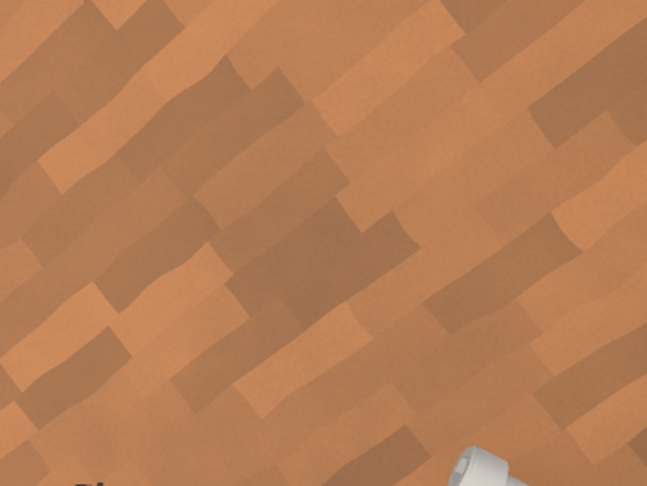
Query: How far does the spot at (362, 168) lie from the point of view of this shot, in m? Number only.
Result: 0.161
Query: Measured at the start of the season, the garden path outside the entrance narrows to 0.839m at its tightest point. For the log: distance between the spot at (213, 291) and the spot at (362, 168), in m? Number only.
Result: 0.044
